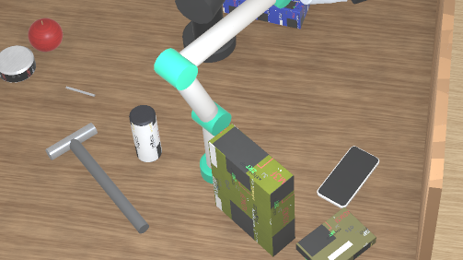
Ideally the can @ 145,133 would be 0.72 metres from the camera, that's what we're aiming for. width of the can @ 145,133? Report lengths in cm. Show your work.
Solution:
Distance ≈ 223.1 cm
Edge pixels: (132, 136), (158, 131)
Apparent span = √((158 - 132)² + (136 - 131)²) = 26 px
Focal length ≈ 1100 px
True span = distance · apparent span / focal length = 223.1 · 26 / 1100 = 5.3 cm
